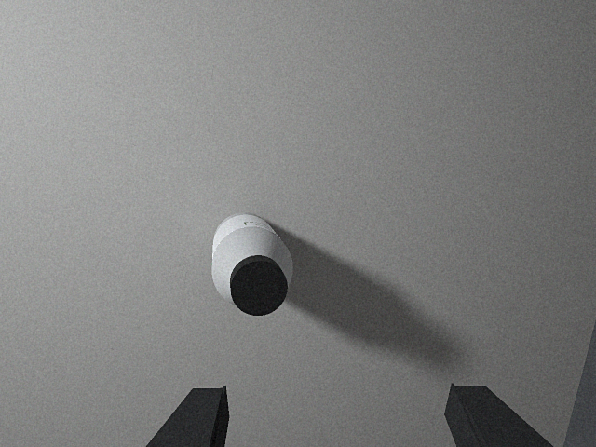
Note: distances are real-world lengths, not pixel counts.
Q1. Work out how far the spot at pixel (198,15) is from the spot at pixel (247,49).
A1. About 4.2 cm, straight-line.

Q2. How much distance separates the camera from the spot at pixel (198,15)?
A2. It's 30.3 cm away.

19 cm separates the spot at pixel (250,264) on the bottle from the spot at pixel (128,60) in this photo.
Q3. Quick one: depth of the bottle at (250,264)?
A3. Depth: 20.7 cm.

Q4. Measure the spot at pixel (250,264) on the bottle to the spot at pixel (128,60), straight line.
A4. It's 19 cm.

